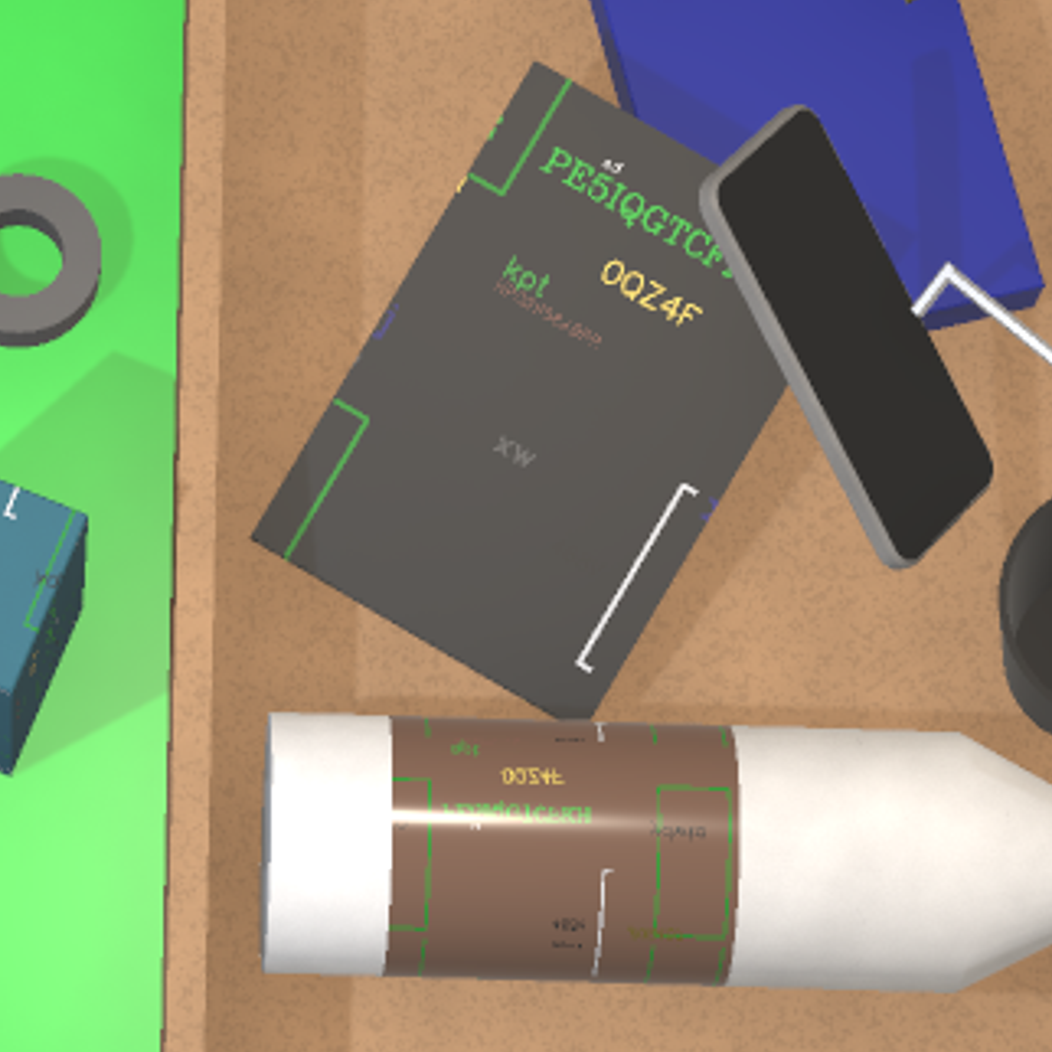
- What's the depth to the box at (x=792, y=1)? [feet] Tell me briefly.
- The depth is 7.4 feet.
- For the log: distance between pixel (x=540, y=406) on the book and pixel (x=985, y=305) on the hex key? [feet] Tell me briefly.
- Around 0.5 feet.
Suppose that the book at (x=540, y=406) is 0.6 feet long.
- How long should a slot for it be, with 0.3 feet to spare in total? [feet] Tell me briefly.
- That comes to 0.9 feet.
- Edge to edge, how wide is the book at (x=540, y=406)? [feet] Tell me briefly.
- 0.4 feet
